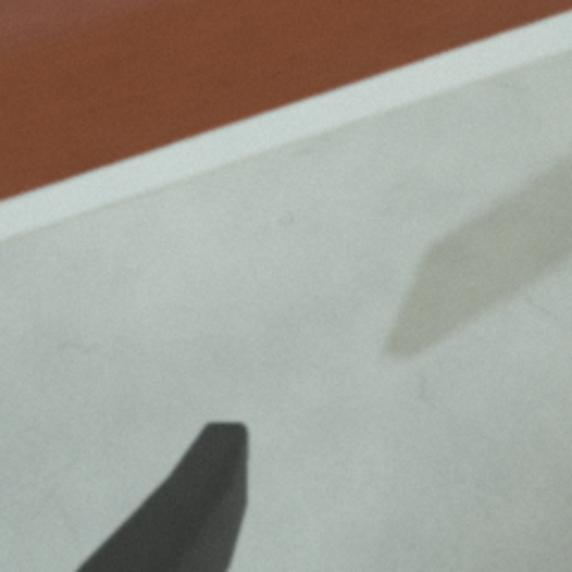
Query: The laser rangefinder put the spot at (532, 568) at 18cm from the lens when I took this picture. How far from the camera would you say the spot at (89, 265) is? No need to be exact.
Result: It's 21cm away.
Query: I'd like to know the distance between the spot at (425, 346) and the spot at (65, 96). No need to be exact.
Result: It comes to 68cm.
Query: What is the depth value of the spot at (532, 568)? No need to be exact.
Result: That's 18cm.
